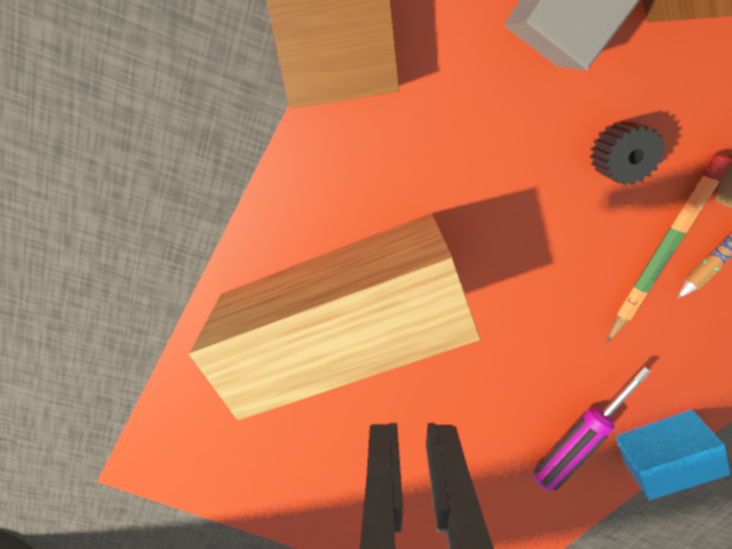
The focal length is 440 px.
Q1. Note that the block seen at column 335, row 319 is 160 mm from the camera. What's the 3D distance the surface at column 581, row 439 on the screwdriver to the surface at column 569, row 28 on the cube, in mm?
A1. 199

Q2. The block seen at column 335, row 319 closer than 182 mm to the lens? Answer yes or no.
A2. Yes

